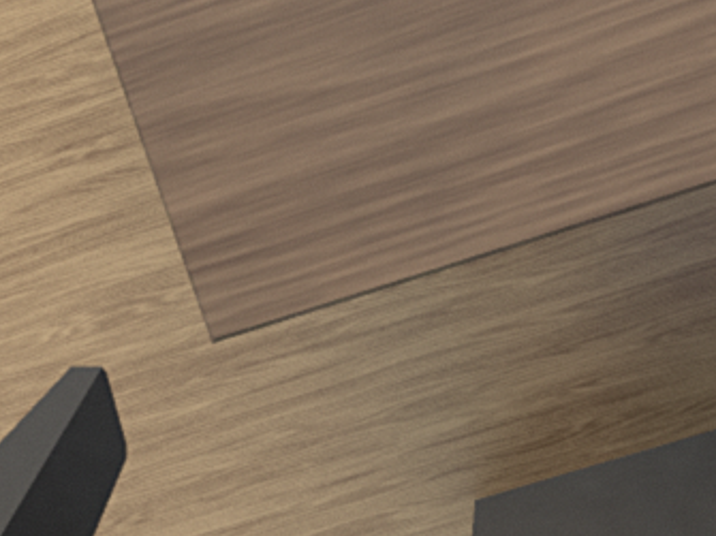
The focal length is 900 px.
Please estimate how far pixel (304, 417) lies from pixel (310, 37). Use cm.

Somewhere around 80 cm.

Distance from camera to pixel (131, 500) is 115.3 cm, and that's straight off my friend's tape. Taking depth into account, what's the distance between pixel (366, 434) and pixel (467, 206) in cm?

I get 77.9 cm.

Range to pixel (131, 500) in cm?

115.3 cm.

